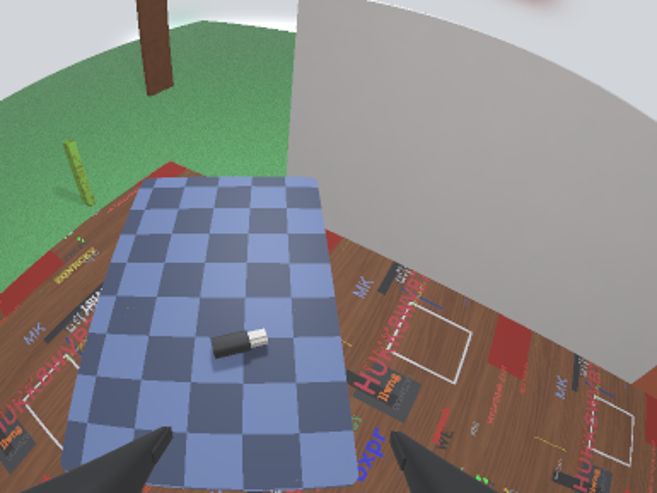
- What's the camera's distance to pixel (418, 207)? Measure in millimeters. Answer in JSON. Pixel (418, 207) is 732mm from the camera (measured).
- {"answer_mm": 732}
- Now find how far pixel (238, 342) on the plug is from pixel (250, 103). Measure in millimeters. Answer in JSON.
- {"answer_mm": 2682}
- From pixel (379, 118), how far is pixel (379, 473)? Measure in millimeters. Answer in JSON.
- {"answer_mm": 589}
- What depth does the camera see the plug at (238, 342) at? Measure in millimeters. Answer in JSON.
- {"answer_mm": 279}
